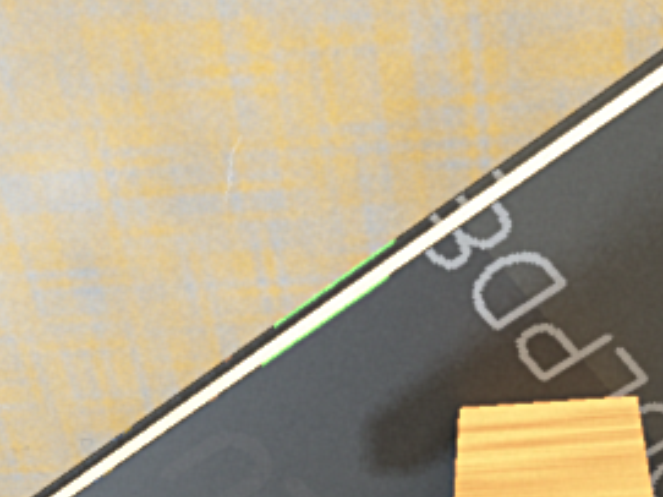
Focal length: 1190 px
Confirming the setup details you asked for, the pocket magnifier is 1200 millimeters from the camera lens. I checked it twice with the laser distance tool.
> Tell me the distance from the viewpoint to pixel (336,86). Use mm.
150
